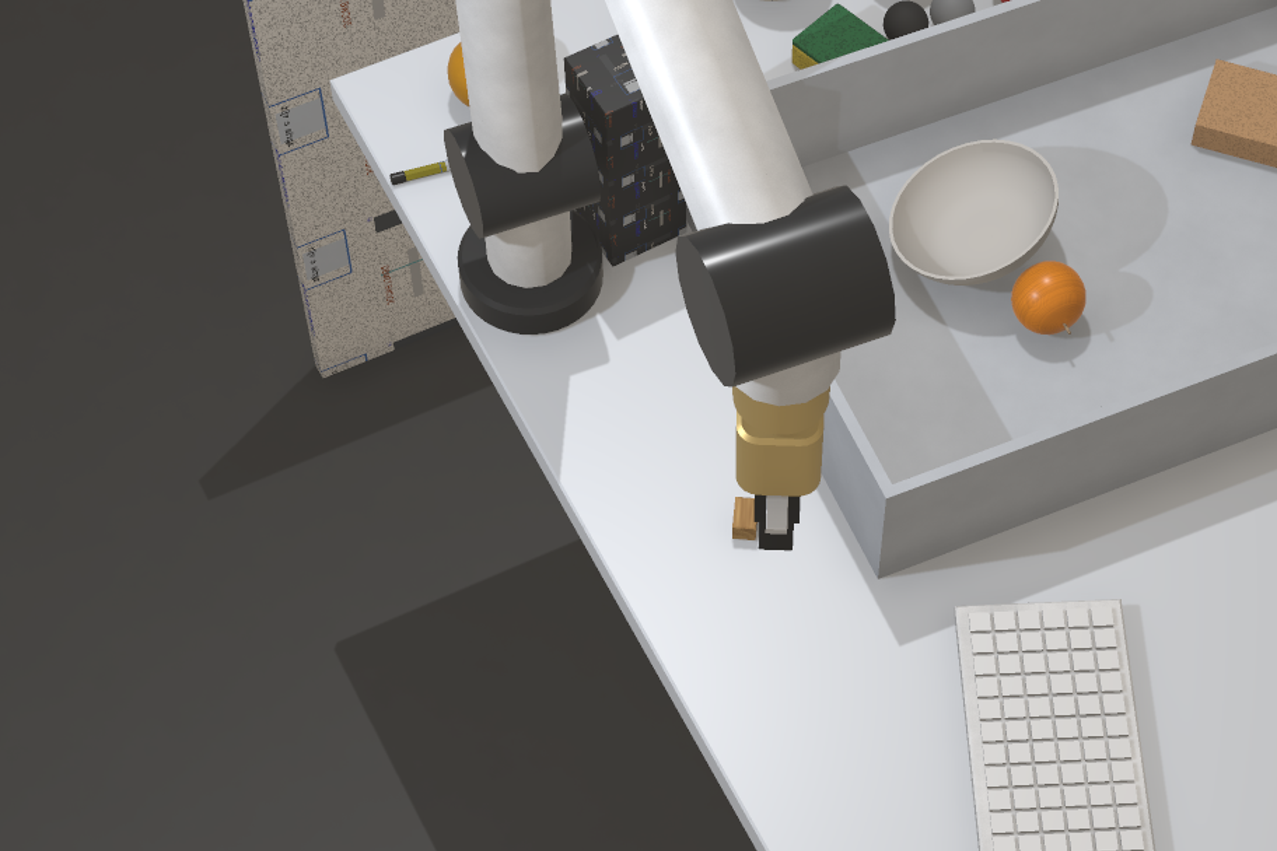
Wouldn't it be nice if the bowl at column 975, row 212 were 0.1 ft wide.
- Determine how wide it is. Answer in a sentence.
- It measures about 0.5 ft.
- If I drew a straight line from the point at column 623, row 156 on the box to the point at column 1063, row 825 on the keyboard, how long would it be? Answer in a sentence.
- The distance is about 2.1 ft.
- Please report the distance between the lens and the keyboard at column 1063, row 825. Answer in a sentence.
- That's 7.2 ft.
